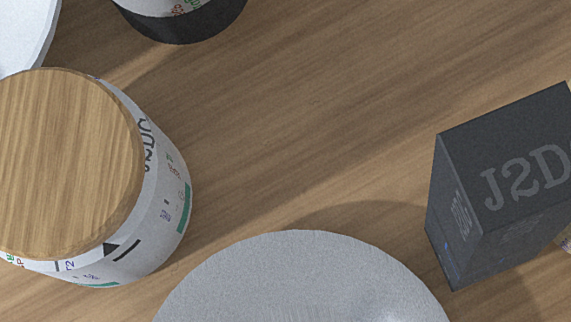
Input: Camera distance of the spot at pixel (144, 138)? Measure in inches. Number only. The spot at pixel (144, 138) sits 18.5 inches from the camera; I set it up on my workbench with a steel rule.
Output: 18.5
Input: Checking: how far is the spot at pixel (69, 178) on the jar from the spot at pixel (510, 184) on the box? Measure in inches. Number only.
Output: 8.5
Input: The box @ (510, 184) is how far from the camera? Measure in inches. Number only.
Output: 12.7
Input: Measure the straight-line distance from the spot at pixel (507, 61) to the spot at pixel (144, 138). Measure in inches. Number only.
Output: 8.3
